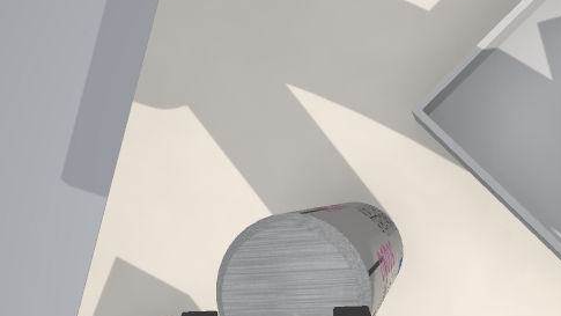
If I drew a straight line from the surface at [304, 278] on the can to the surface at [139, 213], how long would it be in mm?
198 millimeters
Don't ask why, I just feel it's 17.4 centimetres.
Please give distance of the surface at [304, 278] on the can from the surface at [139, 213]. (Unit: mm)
198 millimeters
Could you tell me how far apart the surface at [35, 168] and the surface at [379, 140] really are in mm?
1447 millimeters
